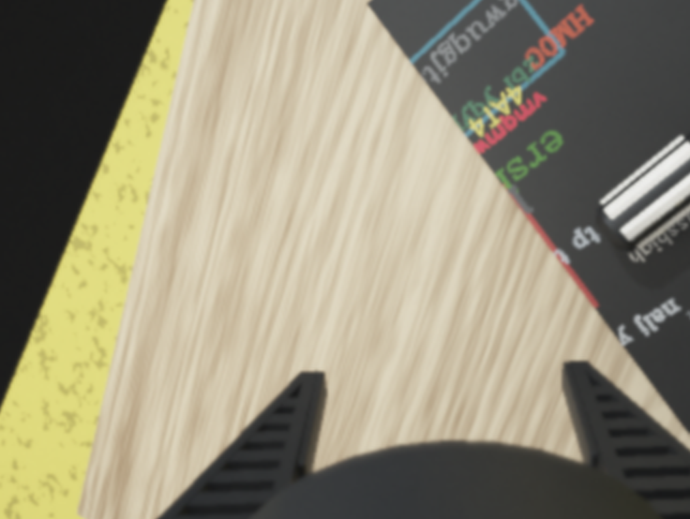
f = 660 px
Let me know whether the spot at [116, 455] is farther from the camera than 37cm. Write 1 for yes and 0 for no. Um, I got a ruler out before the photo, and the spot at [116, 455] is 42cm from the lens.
1
